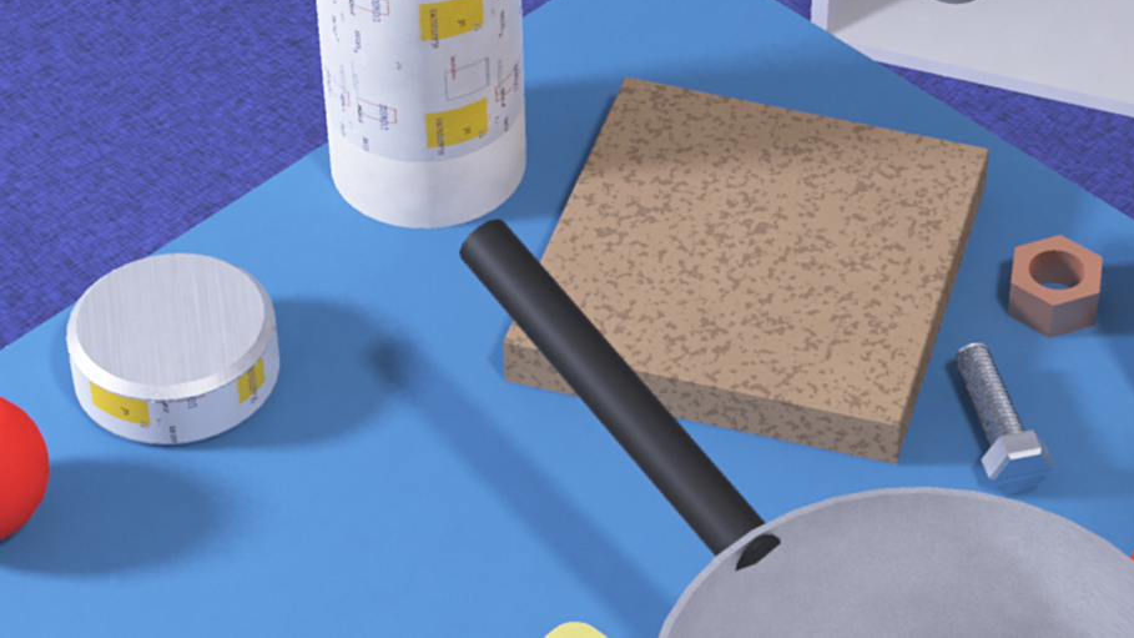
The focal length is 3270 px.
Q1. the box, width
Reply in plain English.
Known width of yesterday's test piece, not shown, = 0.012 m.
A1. 0.2 m wide.

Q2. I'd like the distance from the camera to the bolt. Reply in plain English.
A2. Its depth is about 1.4 m.

